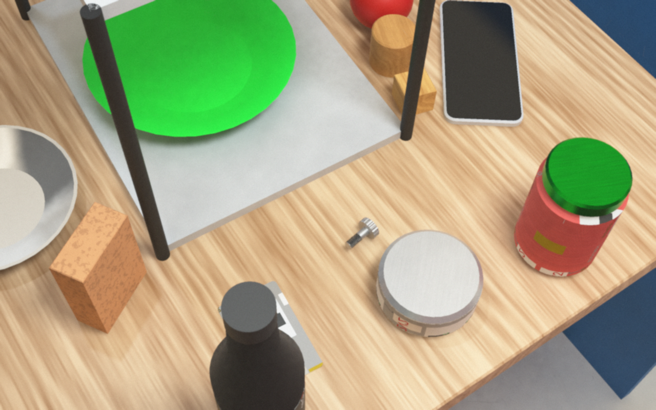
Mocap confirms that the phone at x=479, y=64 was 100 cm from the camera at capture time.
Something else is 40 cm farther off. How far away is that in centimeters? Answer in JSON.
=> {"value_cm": 140}
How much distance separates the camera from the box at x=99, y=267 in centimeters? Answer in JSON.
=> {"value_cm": 75.7}
